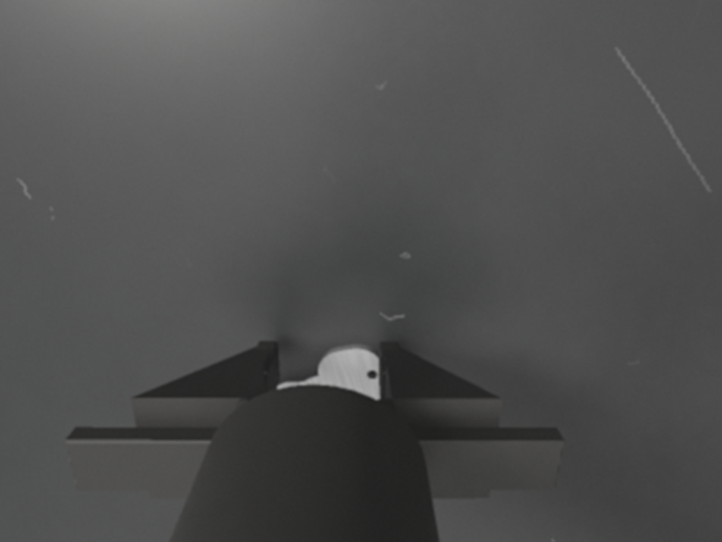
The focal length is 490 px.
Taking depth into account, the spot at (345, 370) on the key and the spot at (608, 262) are 96 mm apart.
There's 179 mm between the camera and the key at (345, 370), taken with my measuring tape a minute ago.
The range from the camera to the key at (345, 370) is 179 mm.
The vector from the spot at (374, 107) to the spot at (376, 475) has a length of 100 mm.
